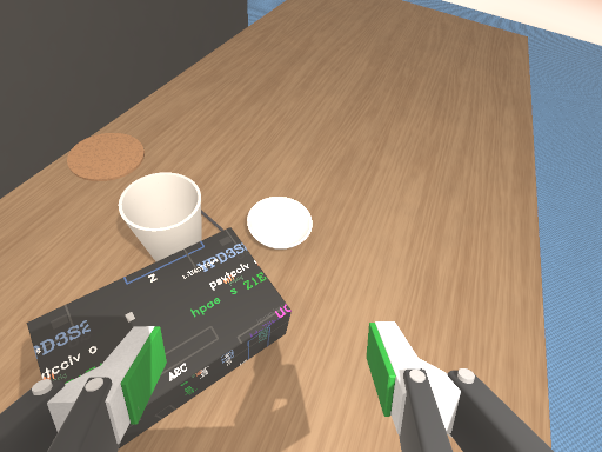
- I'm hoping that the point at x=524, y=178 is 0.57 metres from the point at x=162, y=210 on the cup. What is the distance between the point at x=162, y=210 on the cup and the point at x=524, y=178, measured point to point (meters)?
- 0.571 metres
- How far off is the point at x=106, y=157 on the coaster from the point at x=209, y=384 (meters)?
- 0.348 metres
